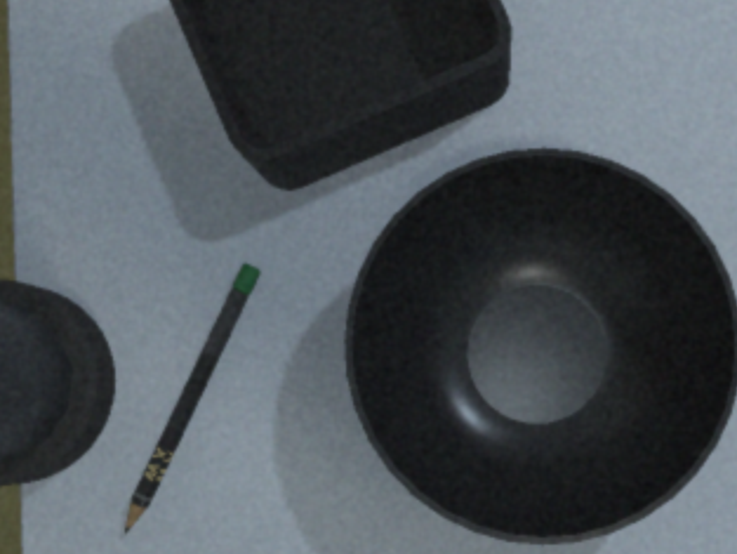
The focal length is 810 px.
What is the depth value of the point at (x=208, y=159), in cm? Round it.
Maybe 40 cm.
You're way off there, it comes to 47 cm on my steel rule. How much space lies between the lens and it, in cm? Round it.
47 cm, going by the figure you gave.
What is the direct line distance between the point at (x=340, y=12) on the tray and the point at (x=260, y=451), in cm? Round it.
It comes to 24 cm.
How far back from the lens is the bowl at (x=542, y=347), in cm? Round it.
Depth: 42 cm.
